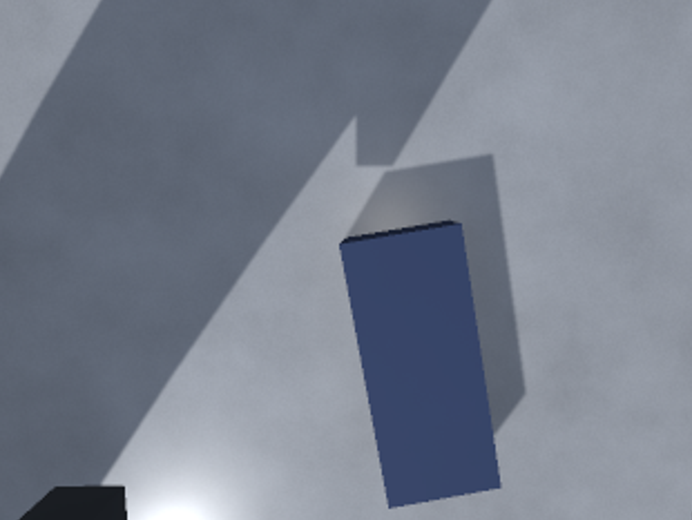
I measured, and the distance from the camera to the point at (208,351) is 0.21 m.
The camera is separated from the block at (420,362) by 0.174 m.
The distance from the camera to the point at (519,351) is 0.202 m.
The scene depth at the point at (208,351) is 0.21 m.
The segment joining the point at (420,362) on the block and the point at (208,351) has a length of 0.08 m.
